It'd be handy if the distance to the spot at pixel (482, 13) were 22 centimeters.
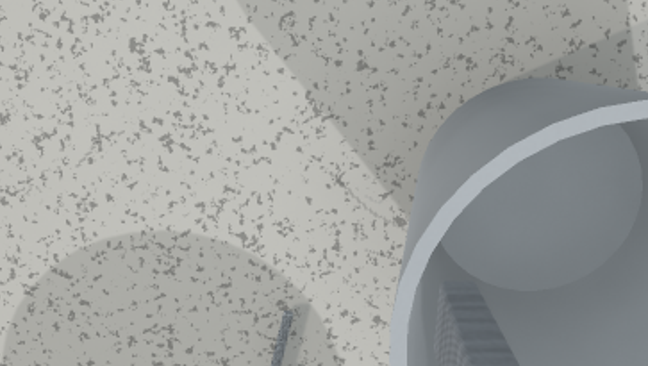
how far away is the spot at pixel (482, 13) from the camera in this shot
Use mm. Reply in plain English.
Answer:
That's 211 millimeters.
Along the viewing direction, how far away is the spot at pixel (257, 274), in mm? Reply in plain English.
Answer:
About 233 millimeters.
